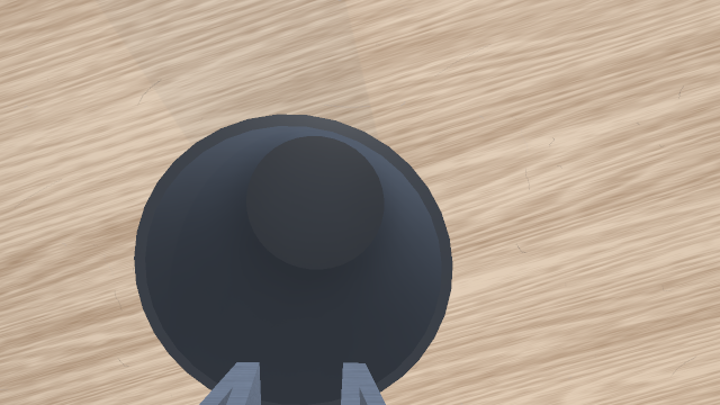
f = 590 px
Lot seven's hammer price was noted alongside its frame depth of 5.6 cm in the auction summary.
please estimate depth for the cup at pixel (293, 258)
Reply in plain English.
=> The camera sees the cup at pixel (293, 258) at a depth of 23.9 cm.
